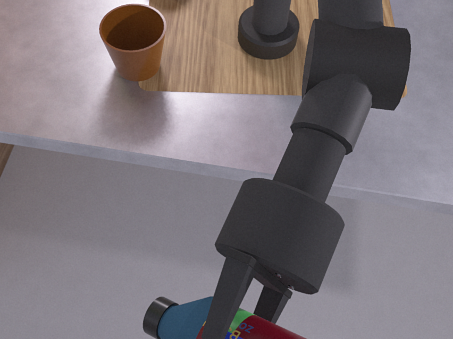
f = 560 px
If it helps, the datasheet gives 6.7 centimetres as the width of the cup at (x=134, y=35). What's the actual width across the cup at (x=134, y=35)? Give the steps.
True size = 6.7 cm (as stated)
Answer: 6.7 cm
